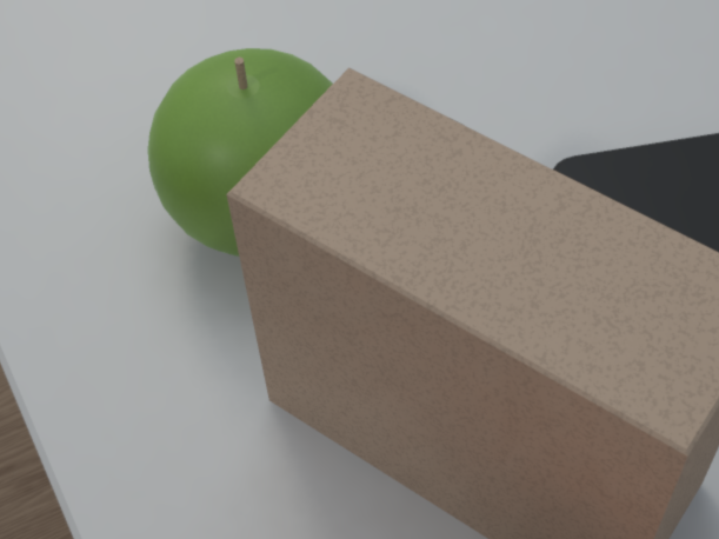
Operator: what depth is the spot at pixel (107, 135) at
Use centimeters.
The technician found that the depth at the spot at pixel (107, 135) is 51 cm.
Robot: 51
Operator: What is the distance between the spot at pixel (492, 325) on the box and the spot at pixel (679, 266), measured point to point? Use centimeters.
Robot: 5.2
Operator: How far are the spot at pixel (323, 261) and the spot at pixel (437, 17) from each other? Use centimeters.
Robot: 24.1
